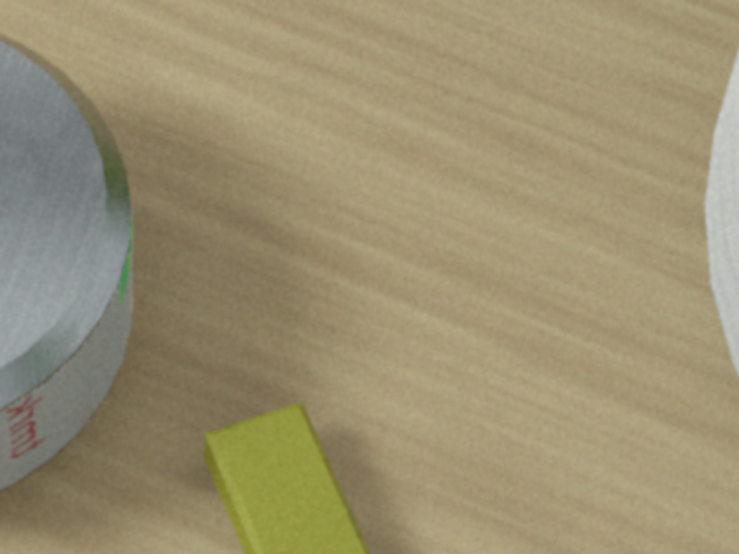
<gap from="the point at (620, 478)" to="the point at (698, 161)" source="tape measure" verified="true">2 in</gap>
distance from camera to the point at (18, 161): 11 in
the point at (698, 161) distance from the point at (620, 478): 2 in
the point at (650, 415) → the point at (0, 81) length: 4 in
